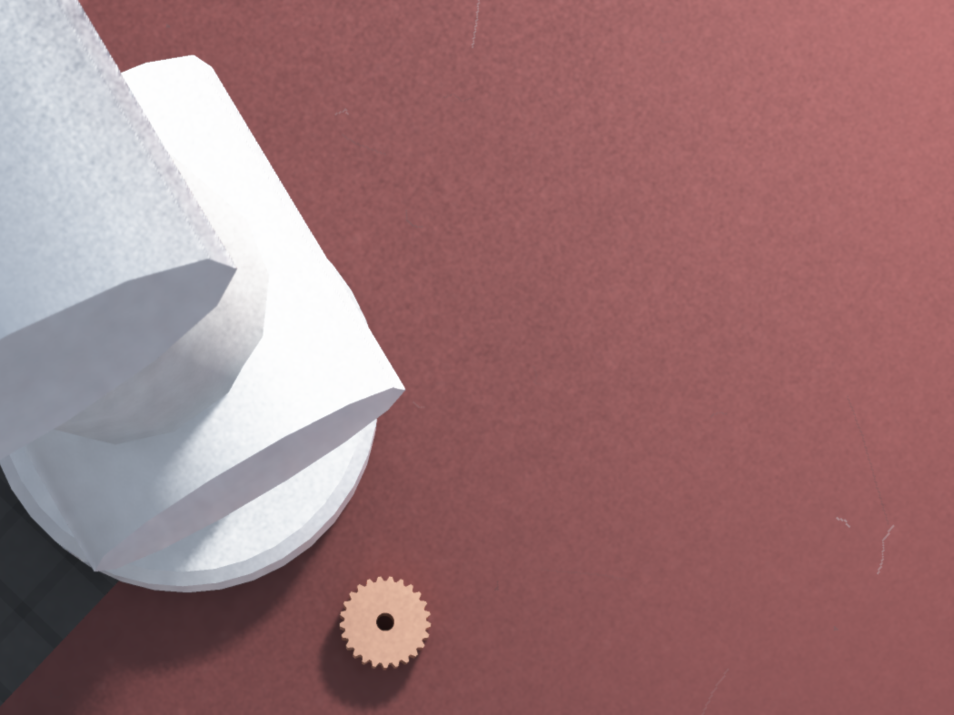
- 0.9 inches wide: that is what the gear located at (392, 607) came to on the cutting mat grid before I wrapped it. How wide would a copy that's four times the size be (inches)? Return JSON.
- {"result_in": 3.6}
